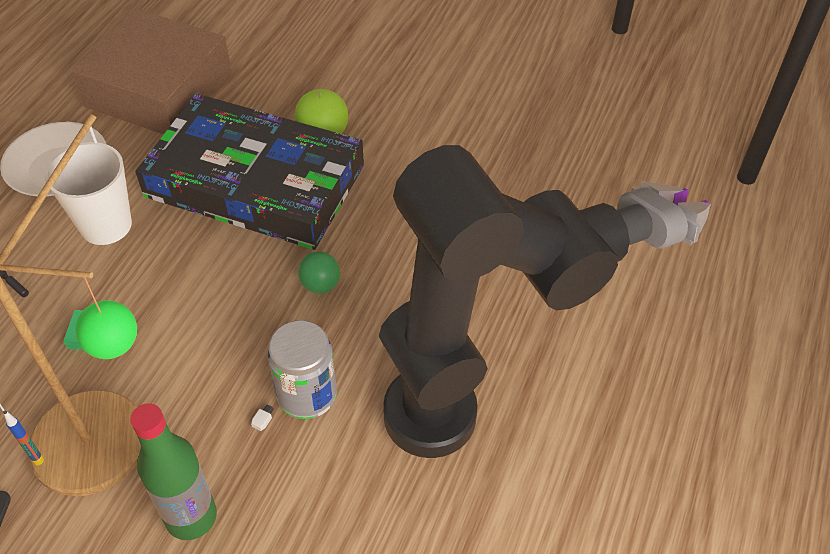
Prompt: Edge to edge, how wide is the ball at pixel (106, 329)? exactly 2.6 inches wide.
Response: 2.6 inches.

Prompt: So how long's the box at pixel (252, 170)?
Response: 13.5 inches.

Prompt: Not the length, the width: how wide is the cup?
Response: 3.1 inches.

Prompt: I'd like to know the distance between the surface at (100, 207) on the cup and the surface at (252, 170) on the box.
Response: 21.2 inches.

